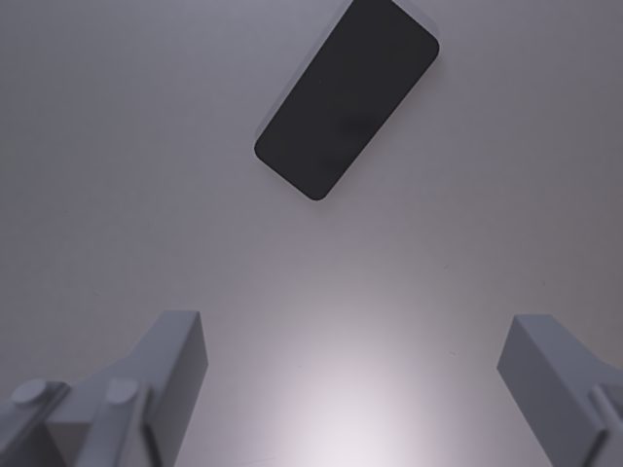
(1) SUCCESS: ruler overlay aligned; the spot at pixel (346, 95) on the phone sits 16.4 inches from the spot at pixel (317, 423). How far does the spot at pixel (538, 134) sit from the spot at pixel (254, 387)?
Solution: 17.6 inches
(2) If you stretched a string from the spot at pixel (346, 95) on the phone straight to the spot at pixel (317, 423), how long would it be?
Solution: 16.4 inches
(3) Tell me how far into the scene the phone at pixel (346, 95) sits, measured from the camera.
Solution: 14.2 inches
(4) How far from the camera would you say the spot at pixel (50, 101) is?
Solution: 16.2 inches
